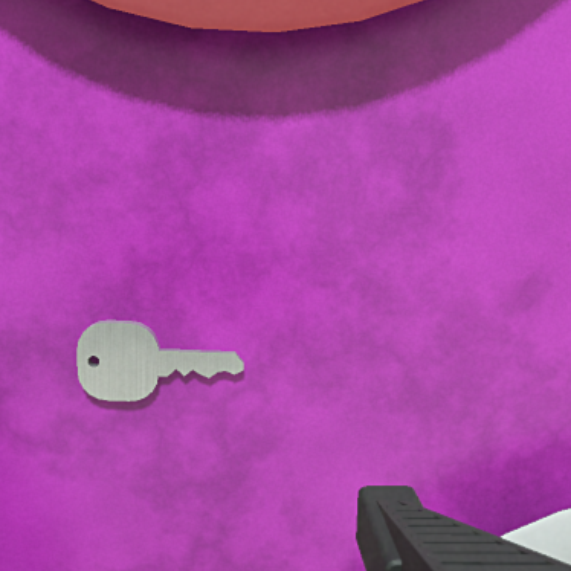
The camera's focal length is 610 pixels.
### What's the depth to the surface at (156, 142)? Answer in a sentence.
The surface at (156, 142) is at a depth of 0.189 m.

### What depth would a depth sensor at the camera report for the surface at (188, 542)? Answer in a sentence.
The distance between the lens and the surface at (188, 542) is 0.215 m.

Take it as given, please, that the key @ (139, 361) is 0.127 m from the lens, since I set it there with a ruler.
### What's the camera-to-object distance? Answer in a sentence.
The distance from the camera to the key @ (139, 361) is 0.127 m.

